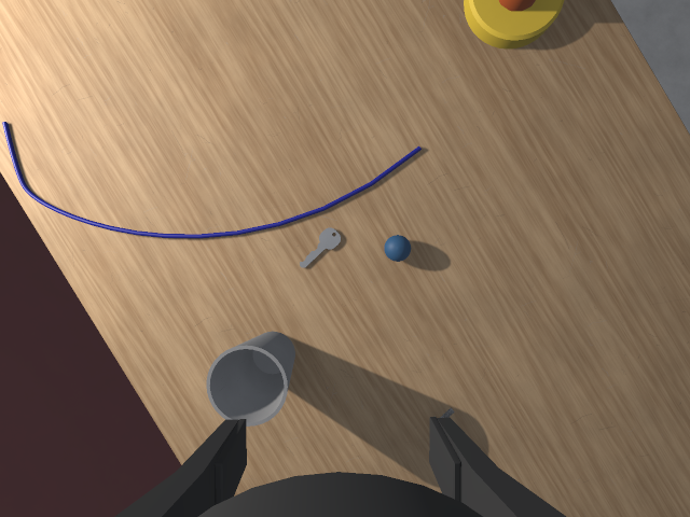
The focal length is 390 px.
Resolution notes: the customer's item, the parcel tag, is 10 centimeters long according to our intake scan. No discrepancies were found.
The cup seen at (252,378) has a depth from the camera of 39 centimeters.
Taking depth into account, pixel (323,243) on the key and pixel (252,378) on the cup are 15 centimeters apart.
